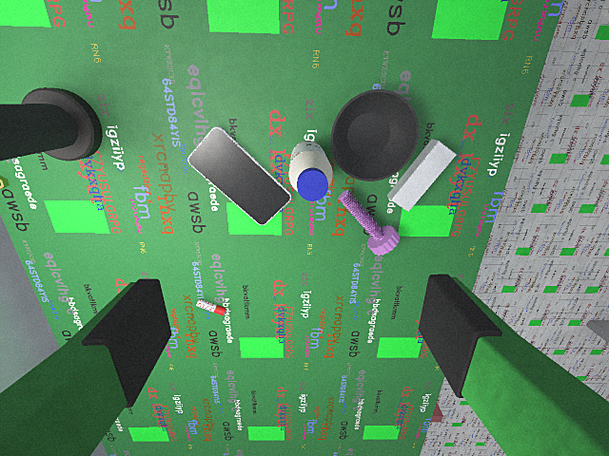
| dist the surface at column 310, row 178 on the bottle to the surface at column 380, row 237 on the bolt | 20.2 cm |
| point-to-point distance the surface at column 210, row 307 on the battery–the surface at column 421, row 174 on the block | 40.4 cm |
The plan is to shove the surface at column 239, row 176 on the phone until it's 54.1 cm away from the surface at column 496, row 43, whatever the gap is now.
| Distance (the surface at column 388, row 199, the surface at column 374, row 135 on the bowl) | 10 cm |
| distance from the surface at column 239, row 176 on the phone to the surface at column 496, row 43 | 37.3 cm |
